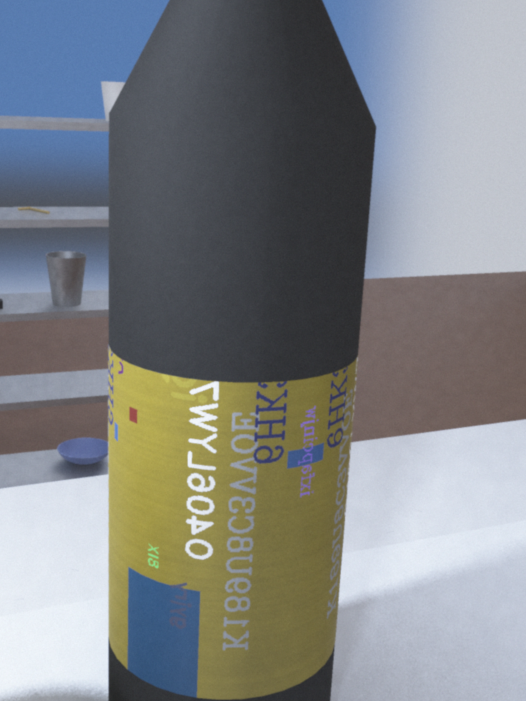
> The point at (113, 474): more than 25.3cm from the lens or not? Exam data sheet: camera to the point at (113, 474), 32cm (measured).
yep
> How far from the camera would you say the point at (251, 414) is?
about 28.8cm
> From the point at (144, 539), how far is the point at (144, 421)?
about 4.2cm
